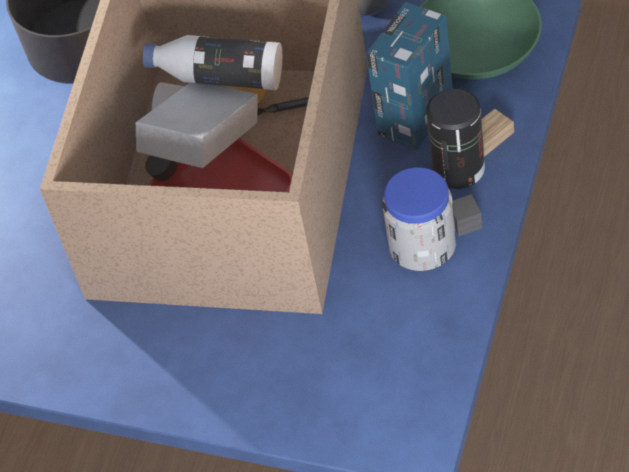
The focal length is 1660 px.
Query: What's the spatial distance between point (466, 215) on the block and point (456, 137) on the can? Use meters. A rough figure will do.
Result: The distance is about 0.1m.
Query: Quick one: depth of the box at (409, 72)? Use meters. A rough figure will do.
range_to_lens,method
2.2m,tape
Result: That's 2.2m.
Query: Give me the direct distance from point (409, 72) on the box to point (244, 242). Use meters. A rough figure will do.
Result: I get 0.3m.
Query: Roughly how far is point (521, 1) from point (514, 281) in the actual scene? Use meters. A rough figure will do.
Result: I get 0.9m.
